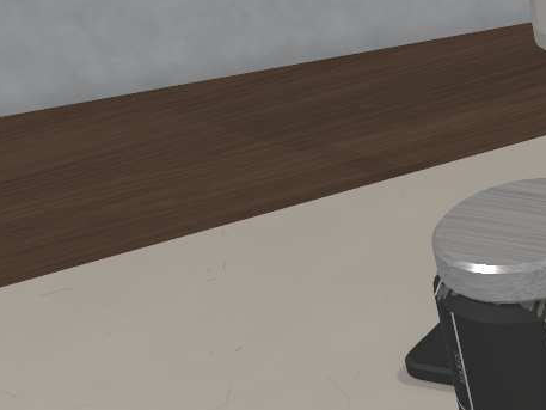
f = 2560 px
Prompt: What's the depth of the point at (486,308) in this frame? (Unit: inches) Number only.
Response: 34.3

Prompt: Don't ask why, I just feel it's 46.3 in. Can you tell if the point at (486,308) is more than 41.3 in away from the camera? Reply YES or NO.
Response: NO.

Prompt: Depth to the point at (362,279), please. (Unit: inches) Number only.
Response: 45.1

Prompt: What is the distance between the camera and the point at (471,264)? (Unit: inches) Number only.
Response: 34.2

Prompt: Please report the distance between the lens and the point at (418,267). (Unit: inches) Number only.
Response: 45

